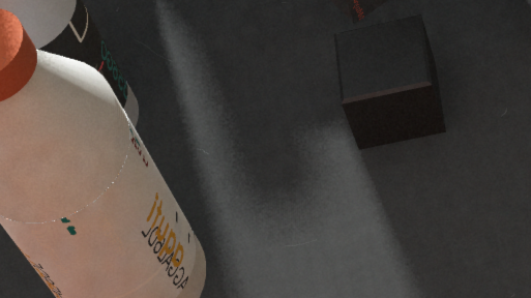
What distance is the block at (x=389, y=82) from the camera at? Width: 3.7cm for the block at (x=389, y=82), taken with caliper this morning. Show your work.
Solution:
Real size = 3.7 cm (your figure)
Edges: (340, 92), (435, 72)
Size in pixels = sqrt((435 - 340)^2 + (92 - 72)^2) = 97 px
Focal length: about 1600 px
Distance from the camera = focal length * real size / size in pixels = 1600 * 3.7 / 97 = 61.0 cm
